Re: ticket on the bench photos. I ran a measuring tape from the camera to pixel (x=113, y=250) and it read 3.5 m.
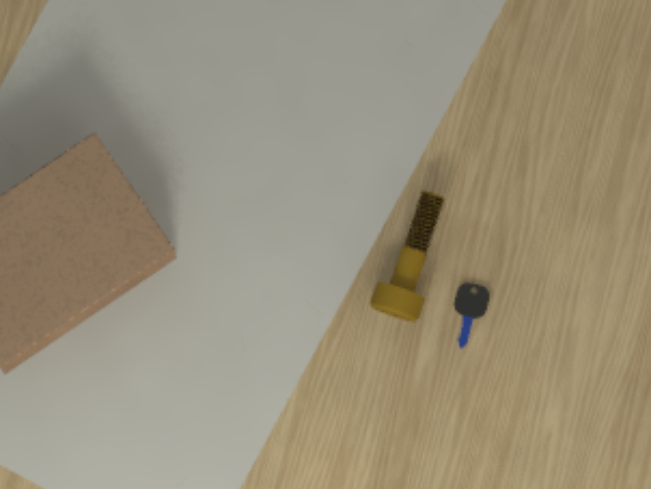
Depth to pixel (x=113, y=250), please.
3.5 m
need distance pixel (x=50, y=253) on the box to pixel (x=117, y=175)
0.08 m
